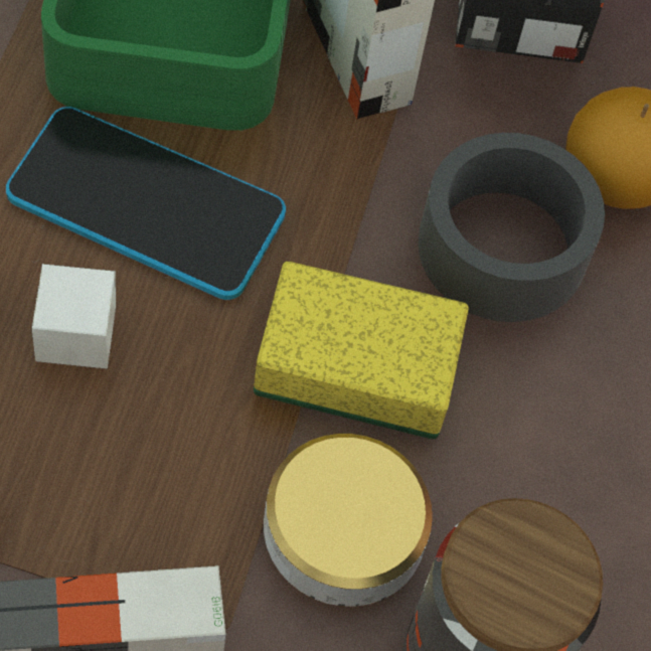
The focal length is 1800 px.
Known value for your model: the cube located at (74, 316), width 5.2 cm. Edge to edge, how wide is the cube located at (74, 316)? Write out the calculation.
Real size ≈ 5.2 cm (your figure)
So the width is 5.2 cm.
